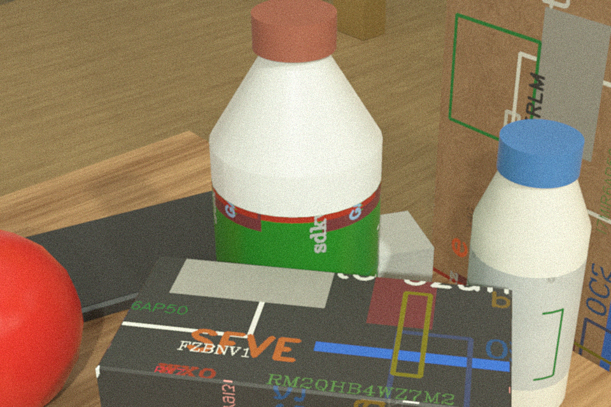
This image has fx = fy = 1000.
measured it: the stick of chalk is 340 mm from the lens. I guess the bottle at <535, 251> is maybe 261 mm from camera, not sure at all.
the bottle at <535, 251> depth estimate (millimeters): 358
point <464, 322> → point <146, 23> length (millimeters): 2997
